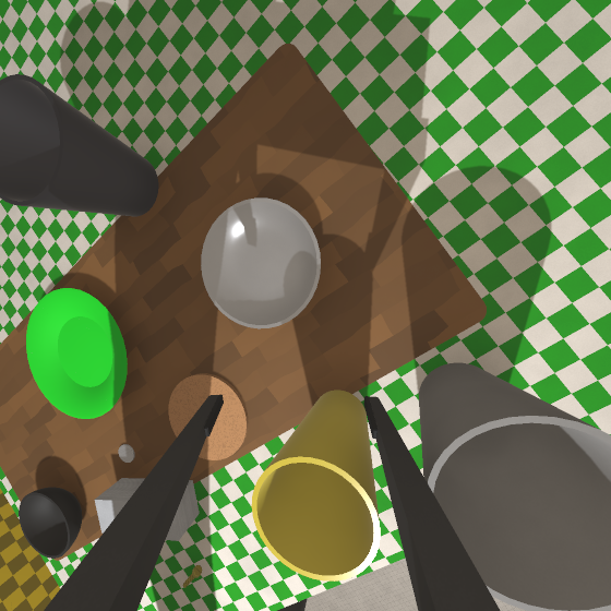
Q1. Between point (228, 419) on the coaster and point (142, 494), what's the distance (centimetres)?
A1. 16.7 cm.

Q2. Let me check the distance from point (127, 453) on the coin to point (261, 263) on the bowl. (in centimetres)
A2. 26.8 cm.

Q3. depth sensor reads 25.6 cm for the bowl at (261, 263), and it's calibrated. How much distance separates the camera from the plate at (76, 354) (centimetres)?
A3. 32.8 cm.

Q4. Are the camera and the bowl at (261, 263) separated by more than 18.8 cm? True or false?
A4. True.

